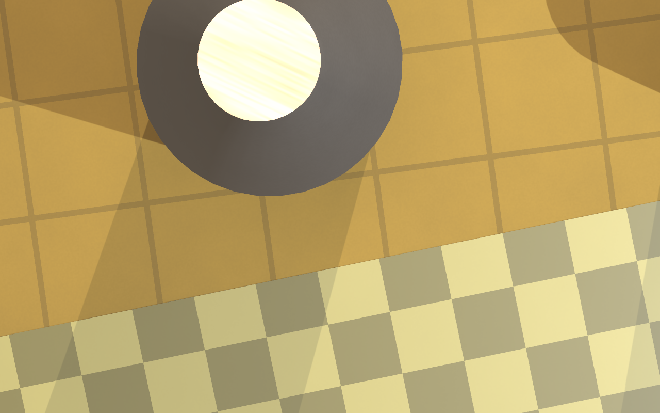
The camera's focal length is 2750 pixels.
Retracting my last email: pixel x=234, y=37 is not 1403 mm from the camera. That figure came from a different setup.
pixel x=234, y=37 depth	668 mm
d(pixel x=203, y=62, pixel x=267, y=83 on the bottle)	17 mm
